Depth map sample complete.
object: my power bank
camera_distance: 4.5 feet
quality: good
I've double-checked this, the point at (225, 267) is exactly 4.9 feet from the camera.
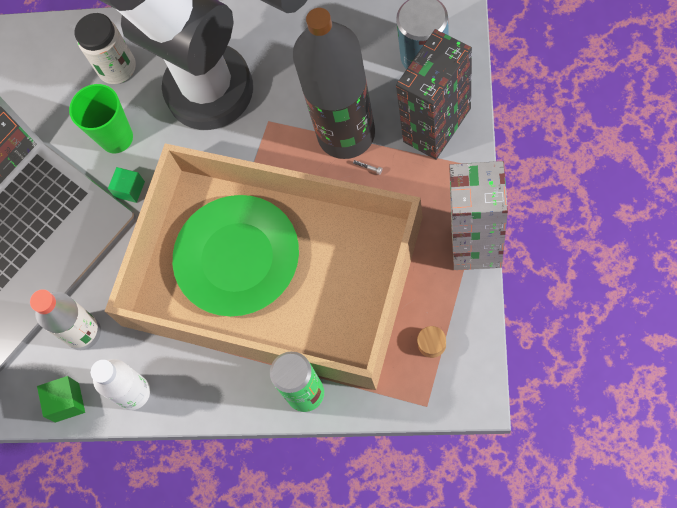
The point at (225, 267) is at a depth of 4.9 feet.
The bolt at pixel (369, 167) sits 5 feet from the camera.
